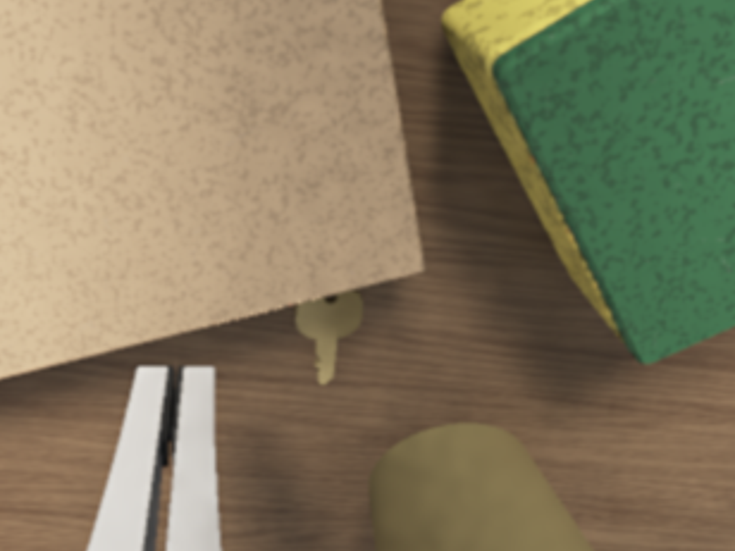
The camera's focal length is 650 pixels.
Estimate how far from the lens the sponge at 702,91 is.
13.7 cm.
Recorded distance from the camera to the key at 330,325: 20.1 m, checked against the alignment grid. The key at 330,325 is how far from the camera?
20.1 m can't be right. It looks like about 20.1 cm.
